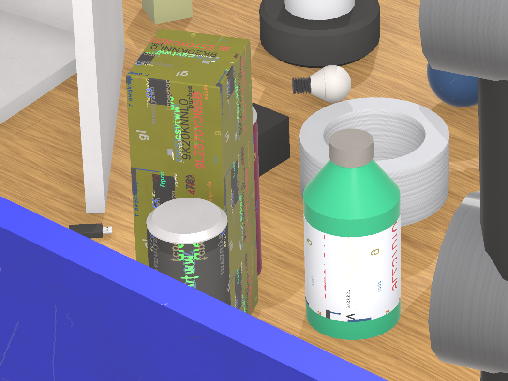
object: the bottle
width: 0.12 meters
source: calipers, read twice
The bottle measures 0.12 meters across.
